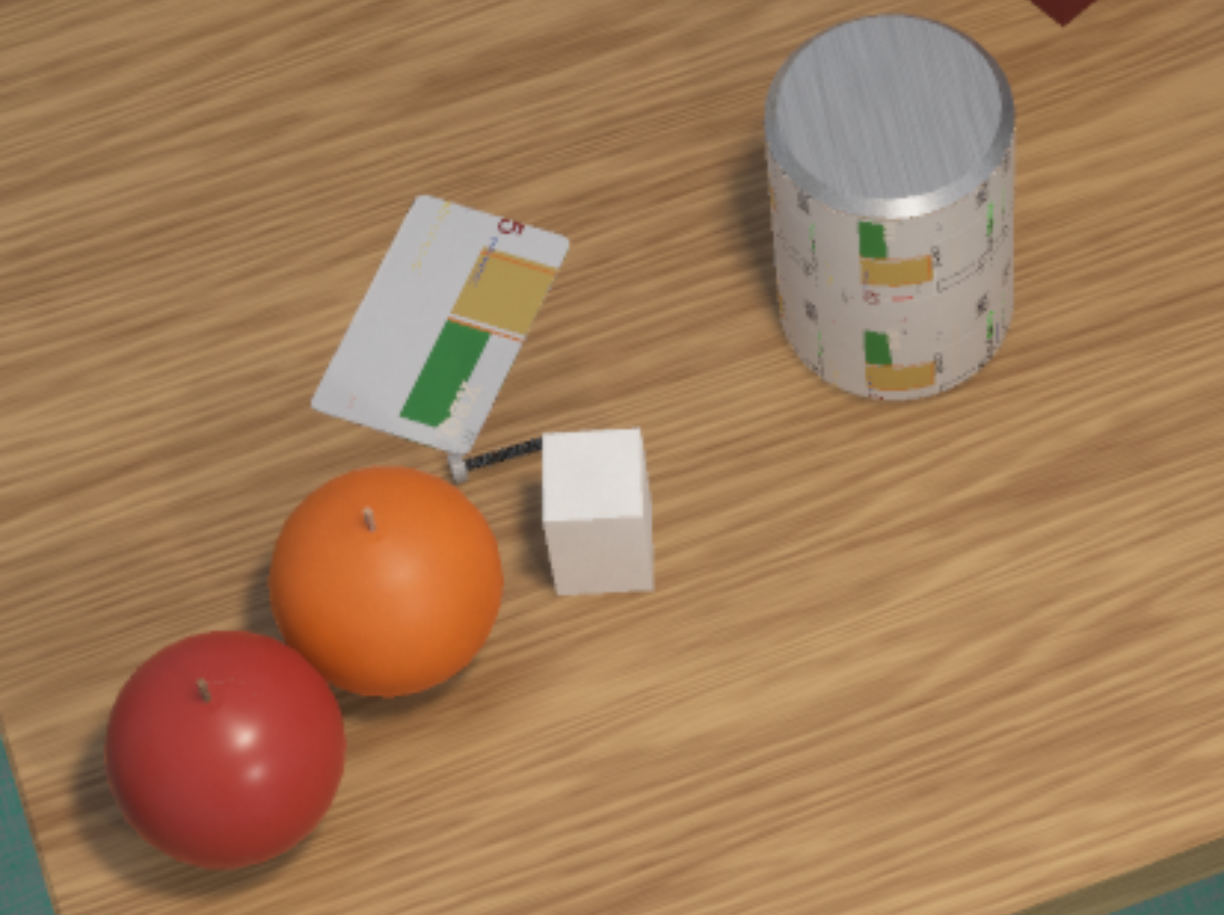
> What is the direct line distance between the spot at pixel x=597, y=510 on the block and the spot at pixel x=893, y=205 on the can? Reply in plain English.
Roughly 126 millimeters in a straight line.
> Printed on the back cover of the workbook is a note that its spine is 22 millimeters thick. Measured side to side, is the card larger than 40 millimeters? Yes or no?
yes
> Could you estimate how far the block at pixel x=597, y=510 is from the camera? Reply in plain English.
Its depth is about 1184 millimeters.
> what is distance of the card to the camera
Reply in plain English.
Somewhere near 1273 millimeters.
